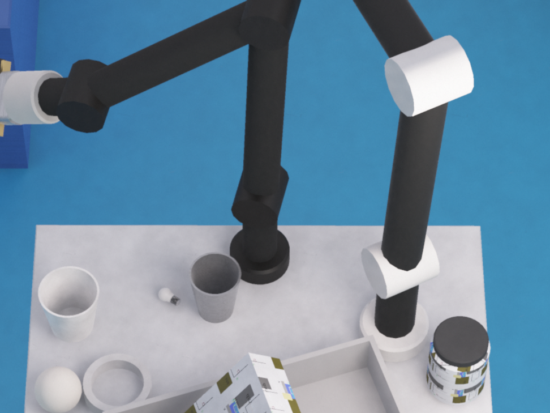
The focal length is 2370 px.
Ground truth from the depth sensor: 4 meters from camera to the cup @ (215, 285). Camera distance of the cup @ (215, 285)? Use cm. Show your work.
Distance ≈ 400.0 cm (as stated)
No estimate is needed, so the answer is 400.0 cm.
